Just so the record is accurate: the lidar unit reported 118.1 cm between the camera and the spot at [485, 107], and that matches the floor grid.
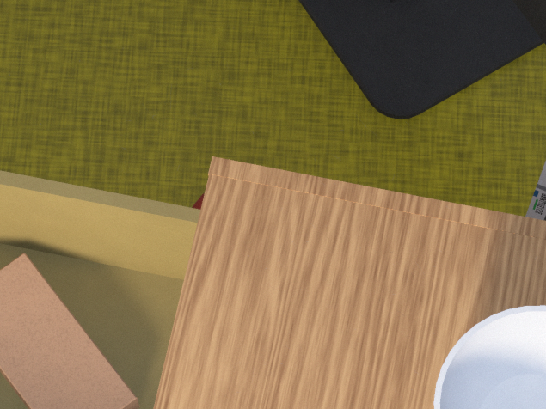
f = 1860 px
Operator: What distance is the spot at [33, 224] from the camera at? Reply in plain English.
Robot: Relative to the camera, the spot at [33, 224] sits at a depth of 95.8 cm.
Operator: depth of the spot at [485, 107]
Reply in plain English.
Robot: The camera is separated from the spot at [485, 107] by 118.1 cm.
